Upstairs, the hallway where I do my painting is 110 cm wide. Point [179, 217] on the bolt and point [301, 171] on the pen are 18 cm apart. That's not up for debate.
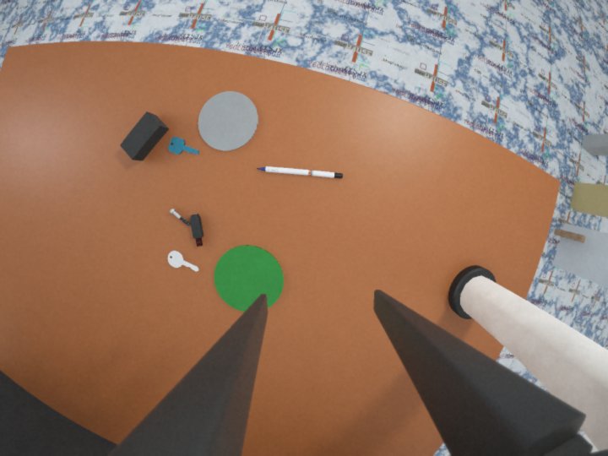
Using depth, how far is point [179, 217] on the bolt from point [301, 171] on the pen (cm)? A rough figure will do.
18 cm
